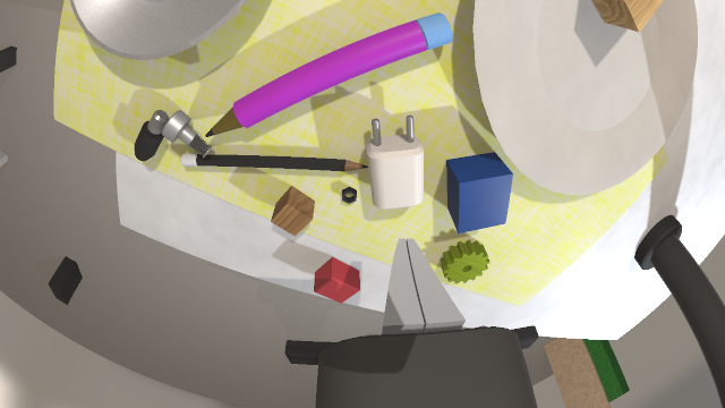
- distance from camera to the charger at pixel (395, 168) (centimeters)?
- 16 centimetres
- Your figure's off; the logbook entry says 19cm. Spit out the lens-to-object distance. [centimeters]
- 19 centimetres
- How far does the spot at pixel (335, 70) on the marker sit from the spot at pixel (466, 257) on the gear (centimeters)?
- 20.5 centimetres
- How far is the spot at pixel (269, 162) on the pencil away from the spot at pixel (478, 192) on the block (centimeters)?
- 15.3 centimetres
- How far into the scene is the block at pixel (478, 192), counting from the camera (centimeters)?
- 20.1 centimetres
